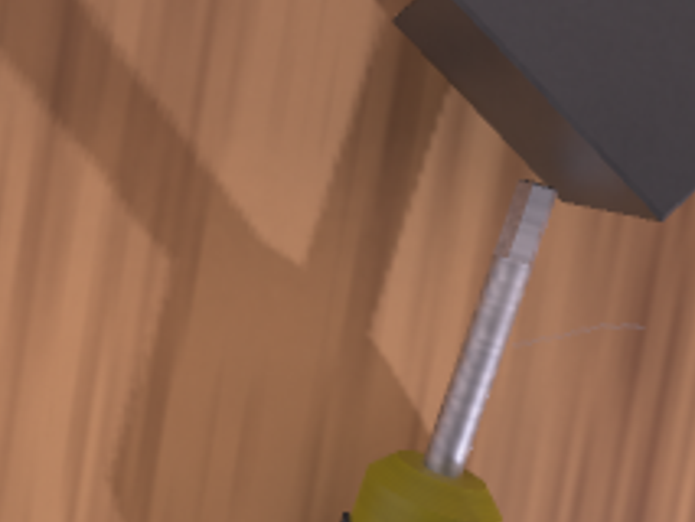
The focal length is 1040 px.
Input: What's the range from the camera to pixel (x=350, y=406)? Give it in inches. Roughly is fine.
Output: 6 in
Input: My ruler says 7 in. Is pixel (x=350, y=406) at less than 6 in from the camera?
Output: nope
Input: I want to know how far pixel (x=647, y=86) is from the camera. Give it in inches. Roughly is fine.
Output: 5 in
